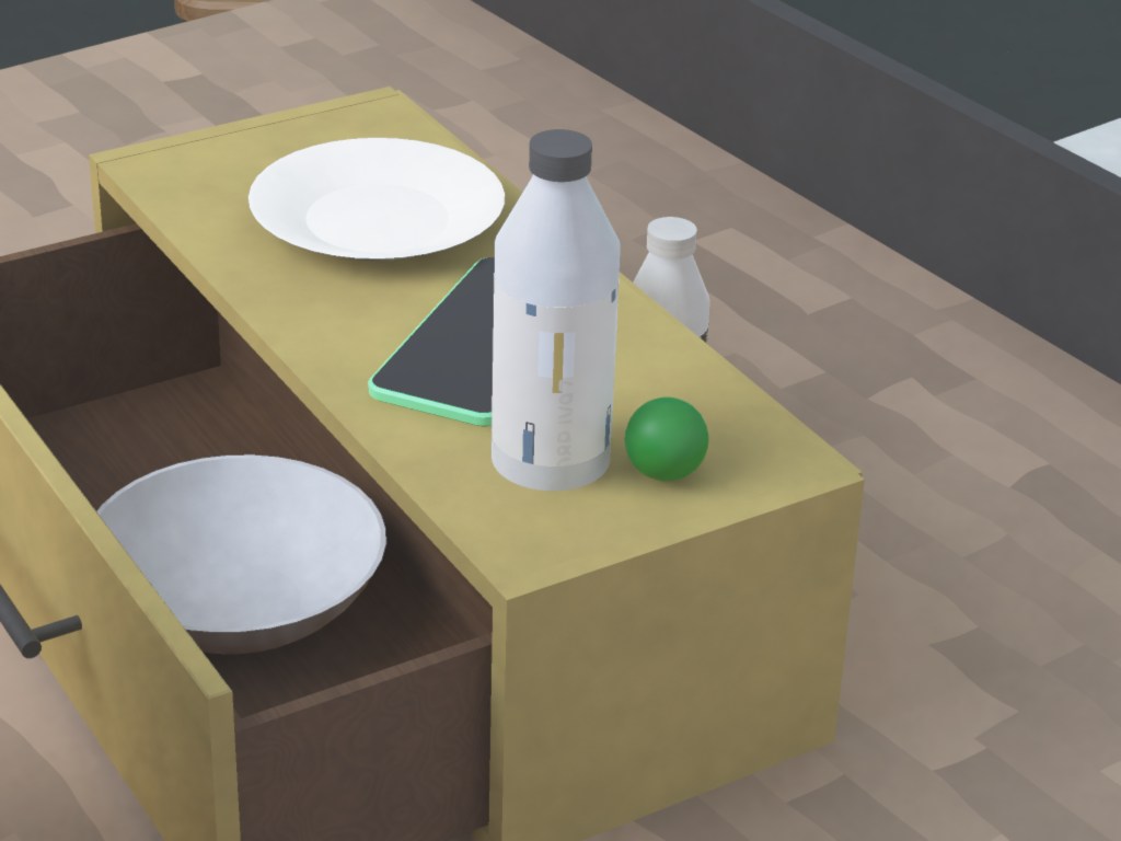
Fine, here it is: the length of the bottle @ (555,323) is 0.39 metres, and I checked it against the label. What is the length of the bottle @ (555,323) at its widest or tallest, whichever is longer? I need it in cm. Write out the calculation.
Real size = 39.0 cm (your figure)
So the length is 39.0 cm.
